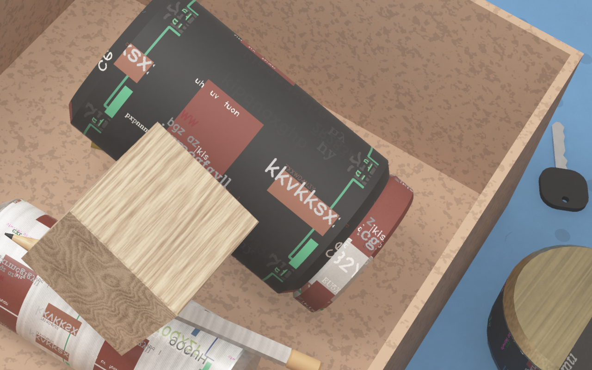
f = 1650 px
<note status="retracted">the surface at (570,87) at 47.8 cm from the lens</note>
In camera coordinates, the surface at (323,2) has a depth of 82.9 cm.
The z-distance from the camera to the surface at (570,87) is 92.9 cm.
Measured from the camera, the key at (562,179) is 88.1 cm away.
